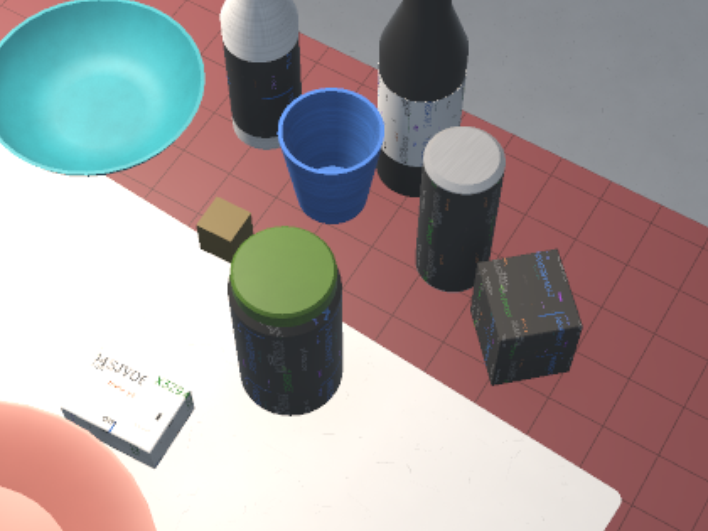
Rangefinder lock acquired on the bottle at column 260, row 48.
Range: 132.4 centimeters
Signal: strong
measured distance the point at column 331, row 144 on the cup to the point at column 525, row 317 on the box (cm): 29.8
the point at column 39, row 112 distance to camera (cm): 148.1
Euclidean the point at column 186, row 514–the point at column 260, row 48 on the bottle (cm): 44.2
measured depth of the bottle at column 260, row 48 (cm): 132.4
